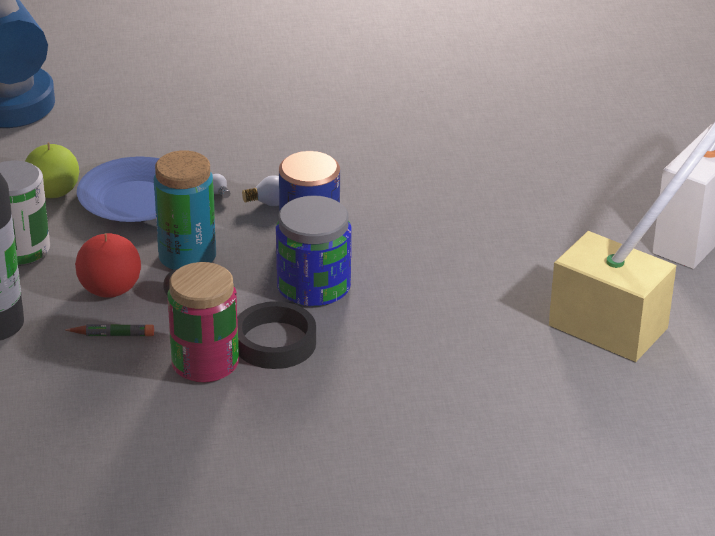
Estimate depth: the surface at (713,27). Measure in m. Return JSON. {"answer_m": 2.79}
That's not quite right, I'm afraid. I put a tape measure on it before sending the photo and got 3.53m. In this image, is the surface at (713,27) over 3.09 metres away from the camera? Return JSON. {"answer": true}
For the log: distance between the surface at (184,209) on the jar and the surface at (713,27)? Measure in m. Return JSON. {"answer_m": 1.21}
